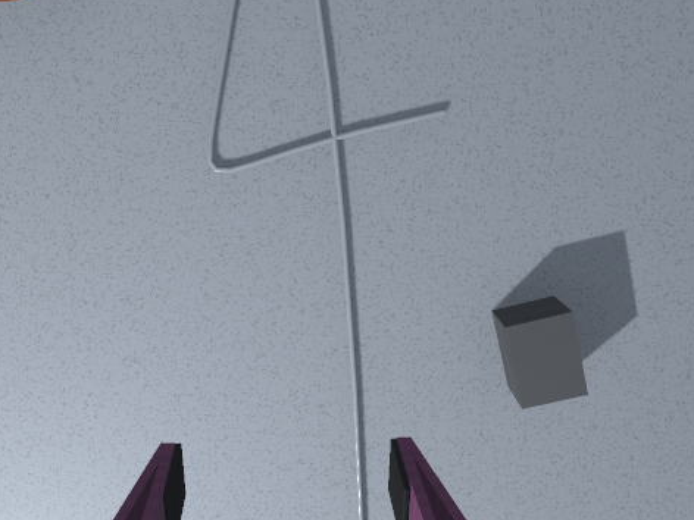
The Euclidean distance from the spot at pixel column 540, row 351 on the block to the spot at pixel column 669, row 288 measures 71 millimetres.
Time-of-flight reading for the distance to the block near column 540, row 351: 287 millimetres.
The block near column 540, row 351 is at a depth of 287 millimetres.
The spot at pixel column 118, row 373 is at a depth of 311 millimetres.
